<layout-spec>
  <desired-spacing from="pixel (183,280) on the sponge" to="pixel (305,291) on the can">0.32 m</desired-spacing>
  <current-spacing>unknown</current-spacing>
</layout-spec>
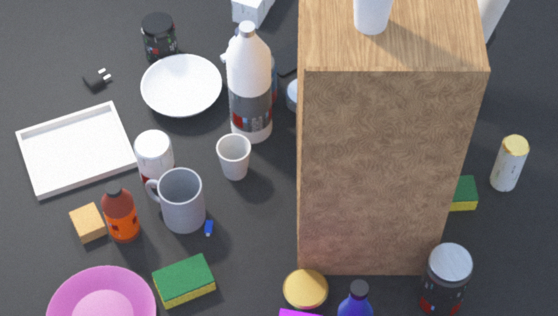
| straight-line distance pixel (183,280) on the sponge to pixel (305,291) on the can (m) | 0.23 |
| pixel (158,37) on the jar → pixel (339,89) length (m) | 0.78 |
